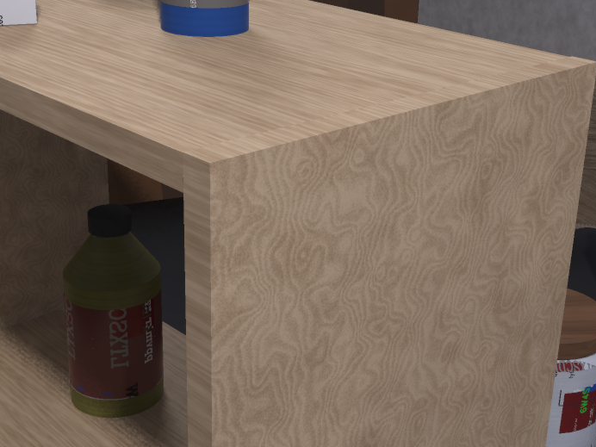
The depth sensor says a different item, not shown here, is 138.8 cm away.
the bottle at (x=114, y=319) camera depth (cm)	67.6
